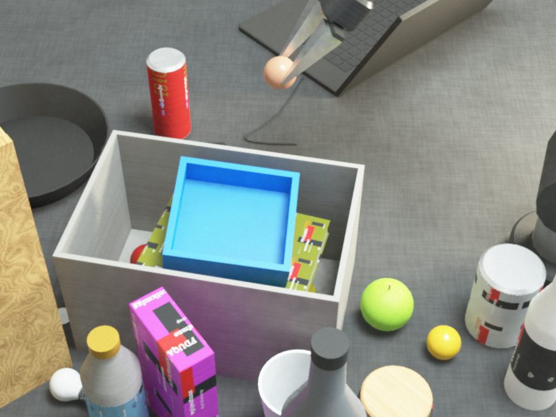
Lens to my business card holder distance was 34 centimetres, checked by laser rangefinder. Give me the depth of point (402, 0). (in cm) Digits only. 155.6
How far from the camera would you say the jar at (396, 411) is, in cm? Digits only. 87.6
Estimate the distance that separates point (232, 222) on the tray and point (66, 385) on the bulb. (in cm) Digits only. 25.4
